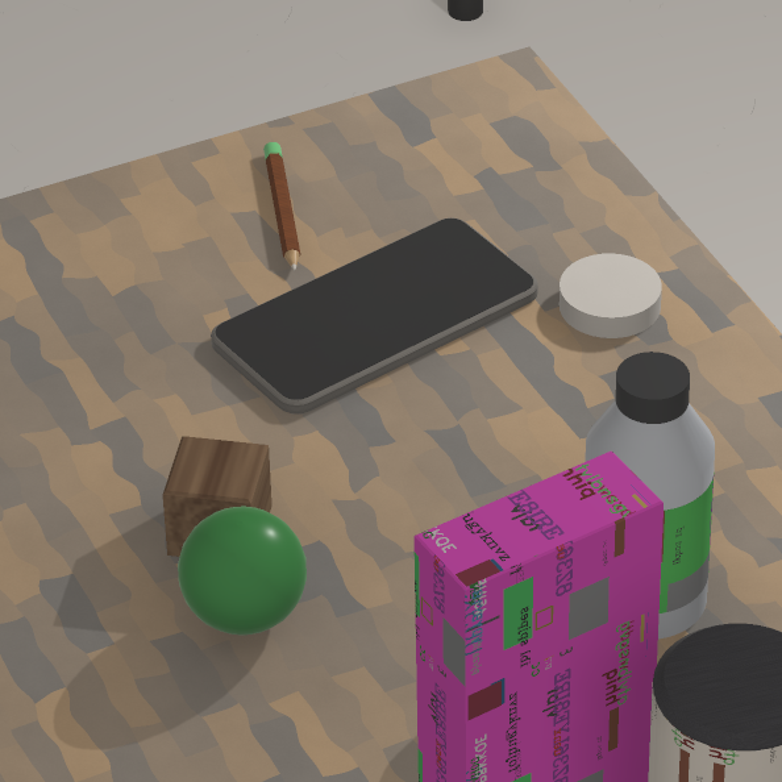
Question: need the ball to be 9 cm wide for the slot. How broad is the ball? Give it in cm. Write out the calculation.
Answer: Depth ≈ 153.6 cm
Opposite edges: (178, 570), (306, 570)
Size in pixels = 306 - 178 = 128 px
Focal length ≈ 3710 px
Actual size = depth × size in pixels / focal length = 153.6 × 128 / 3710 = 5.3 cm
